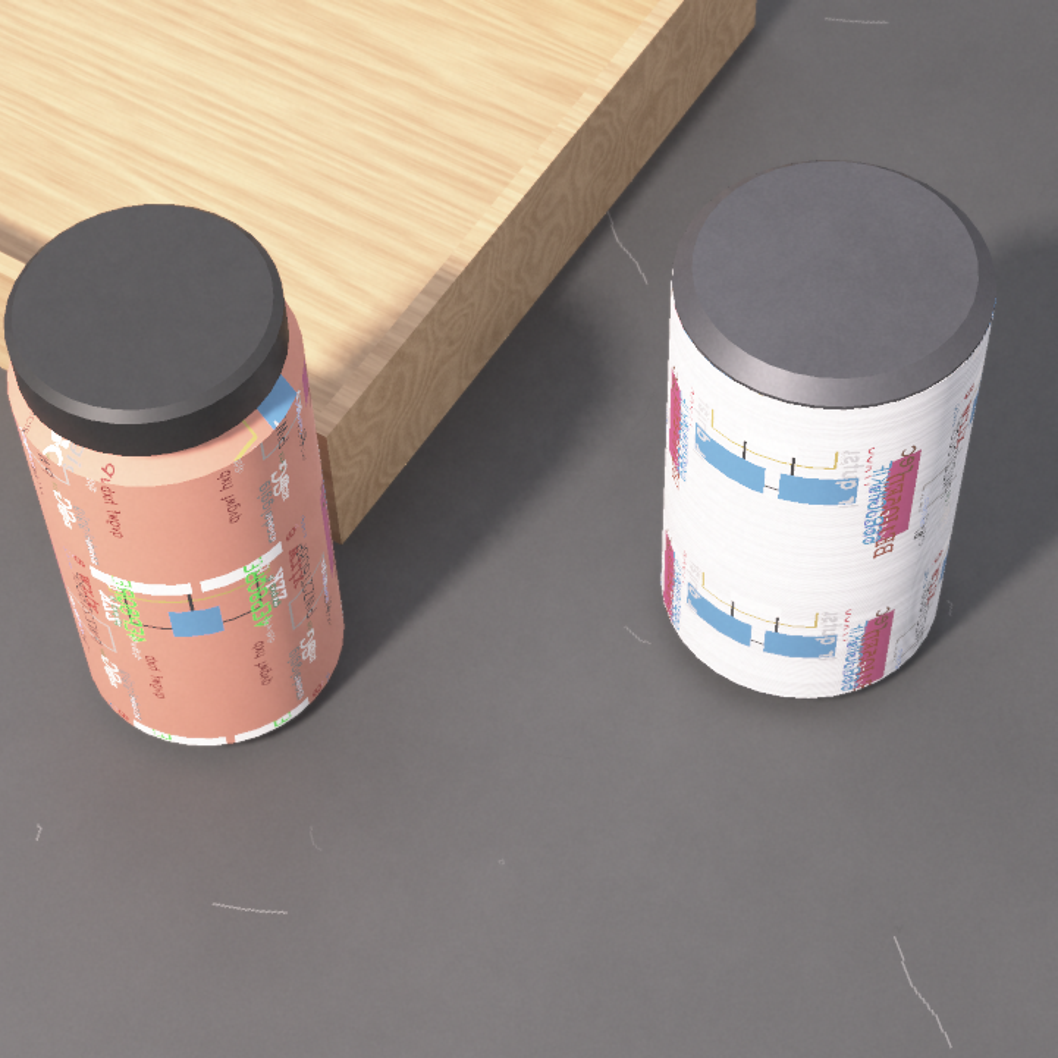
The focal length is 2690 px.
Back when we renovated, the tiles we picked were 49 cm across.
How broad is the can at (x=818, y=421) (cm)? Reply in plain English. Somewhere near 6.4 centimetres.
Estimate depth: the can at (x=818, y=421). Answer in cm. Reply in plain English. Depth: 54.3 centimetres.
